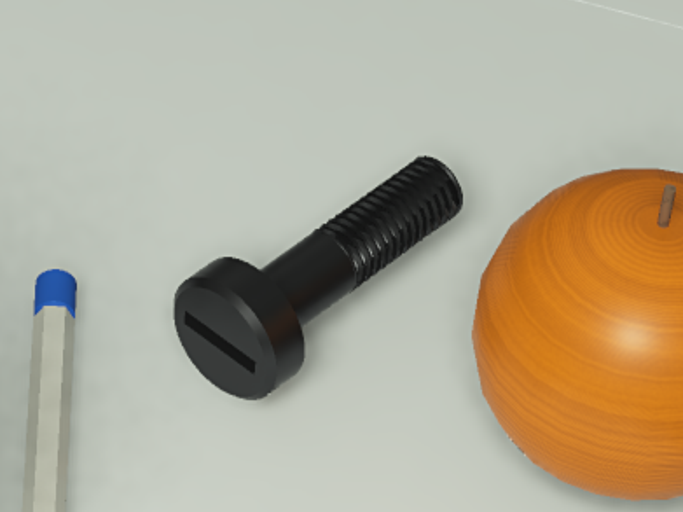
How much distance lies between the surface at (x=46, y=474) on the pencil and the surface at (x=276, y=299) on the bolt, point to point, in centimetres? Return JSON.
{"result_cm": 6.2}
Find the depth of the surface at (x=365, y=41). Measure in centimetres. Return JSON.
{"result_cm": 107.9}
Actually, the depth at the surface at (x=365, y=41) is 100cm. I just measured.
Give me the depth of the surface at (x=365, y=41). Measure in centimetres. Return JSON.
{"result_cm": 100}
